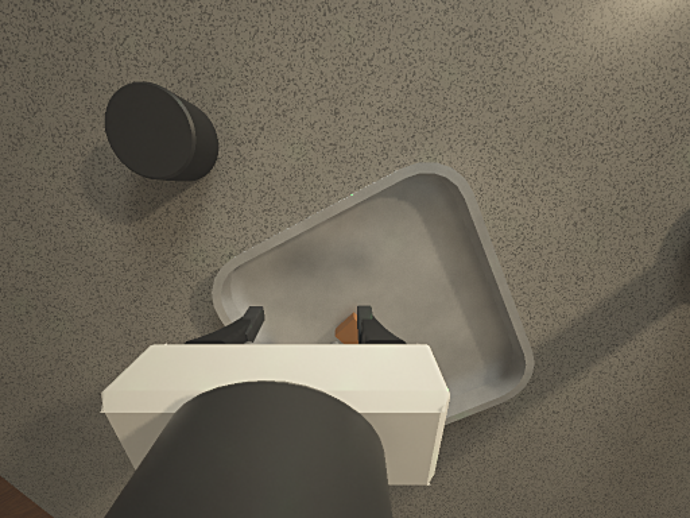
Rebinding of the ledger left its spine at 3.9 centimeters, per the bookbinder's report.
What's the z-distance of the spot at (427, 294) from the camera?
19.7 centimeters
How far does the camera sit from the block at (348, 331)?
19.4 centimeters
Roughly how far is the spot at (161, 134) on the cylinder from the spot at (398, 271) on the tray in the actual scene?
17.4 centimeters
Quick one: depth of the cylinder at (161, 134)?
14.3 centimeters
